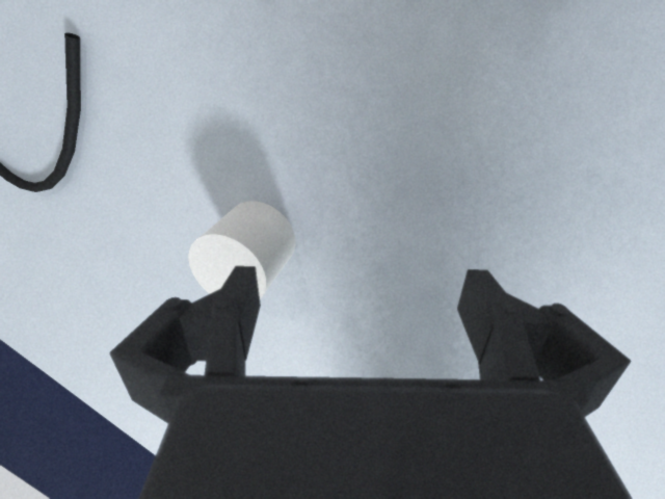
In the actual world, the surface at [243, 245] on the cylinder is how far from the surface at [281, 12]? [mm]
105
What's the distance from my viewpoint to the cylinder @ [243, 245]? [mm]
184
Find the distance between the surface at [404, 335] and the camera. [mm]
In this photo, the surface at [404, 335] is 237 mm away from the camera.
237
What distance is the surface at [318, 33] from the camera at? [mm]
162
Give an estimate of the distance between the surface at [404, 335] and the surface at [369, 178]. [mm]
106
